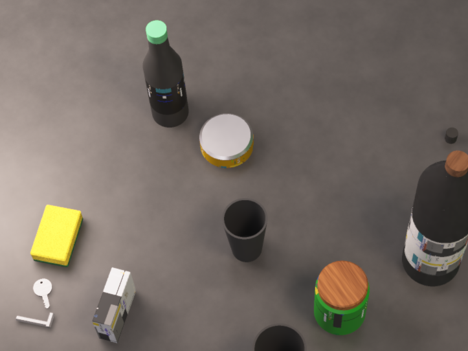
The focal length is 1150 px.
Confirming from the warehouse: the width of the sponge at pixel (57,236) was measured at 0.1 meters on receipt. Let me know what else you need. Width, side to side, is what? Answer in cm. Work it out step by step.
Real span = 10.0 cm (as stated)
No estimate is needed, so the answer is 10.0 cm.
